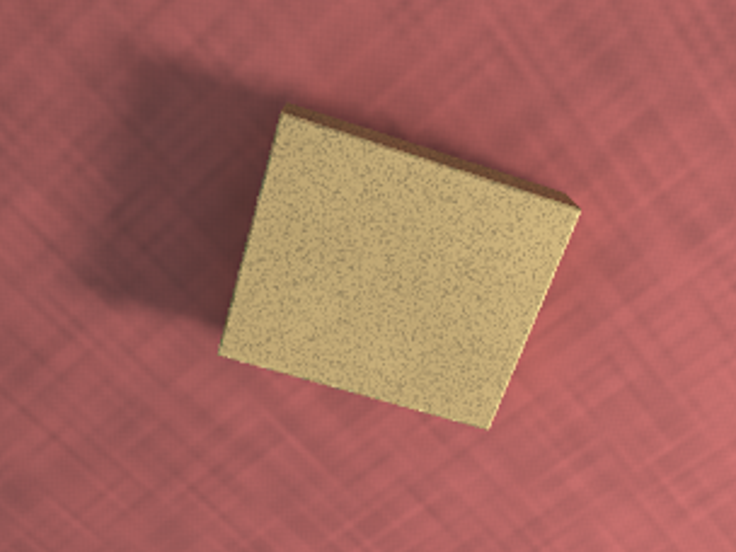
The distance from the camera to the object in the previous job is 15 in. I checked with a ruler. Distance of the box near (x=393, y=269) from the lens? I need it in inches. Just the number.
10

